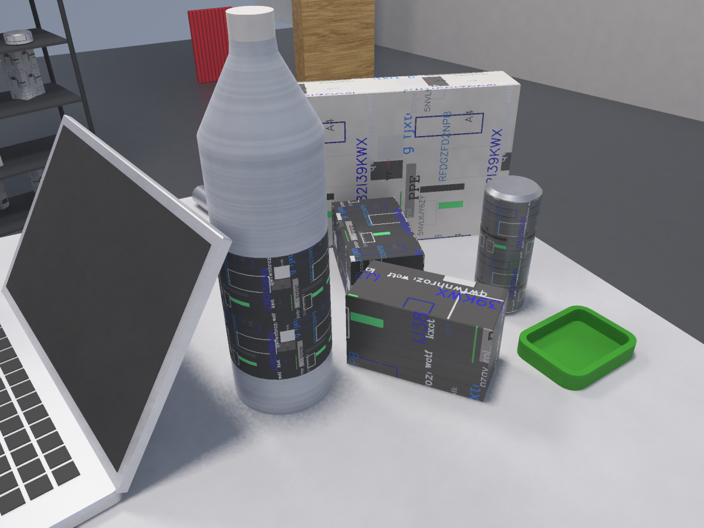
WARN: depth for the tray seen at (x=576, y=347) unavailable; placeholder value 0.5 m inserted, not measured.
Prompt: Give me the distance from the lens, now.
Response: roughly 0.58 m

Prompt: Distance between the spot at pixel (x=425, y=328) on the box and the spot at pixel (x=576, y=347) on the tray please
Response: roughly 0.17 m

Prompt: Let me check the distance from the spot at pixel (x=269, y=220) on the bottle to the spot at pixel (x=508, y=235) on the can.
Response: roughly 0.26 m

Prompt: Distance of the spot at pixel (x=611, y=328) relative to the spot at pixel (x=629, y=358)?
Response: roughly 0.03 m

